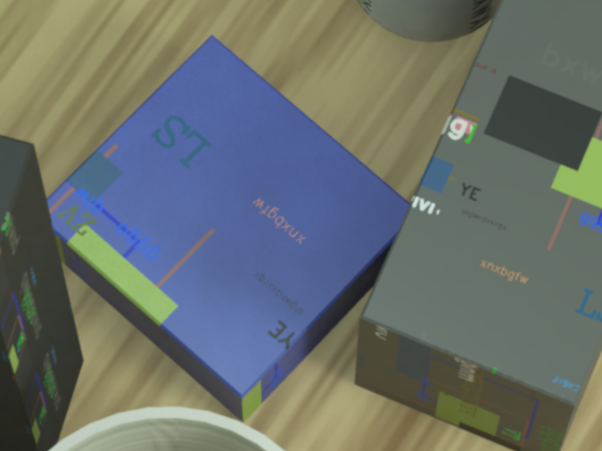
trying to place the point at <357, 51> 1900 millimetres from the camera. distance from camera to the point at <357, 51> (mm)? Depth: 919 millimetres.
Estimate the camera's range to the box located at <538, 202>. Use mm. Around 829 millimetres.
